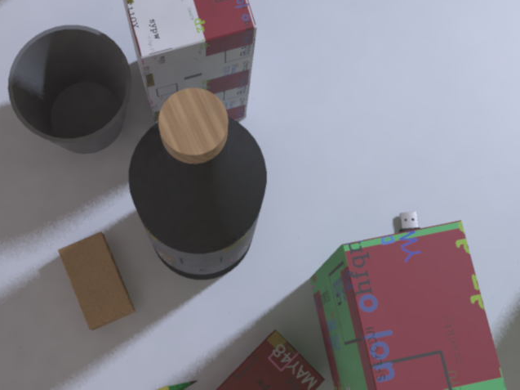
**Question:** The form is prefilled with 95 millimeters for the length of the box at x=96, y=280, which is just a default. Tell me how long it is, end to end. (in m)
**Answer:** 0.062

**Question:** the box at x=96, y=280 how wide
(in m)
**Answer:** 0.034

